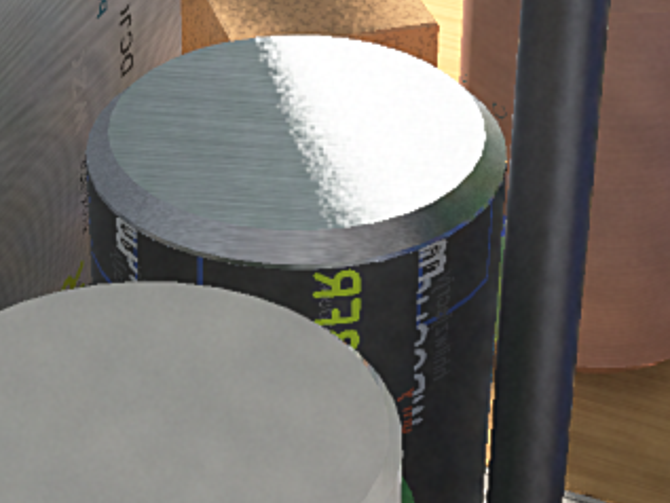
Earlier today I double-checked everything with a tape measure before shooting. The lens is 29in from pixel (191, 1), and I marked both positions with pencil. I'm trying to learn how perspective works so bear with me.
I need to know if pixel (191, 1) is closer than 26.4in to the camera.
no
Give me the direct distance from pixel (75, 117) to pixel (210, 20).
~5.8in
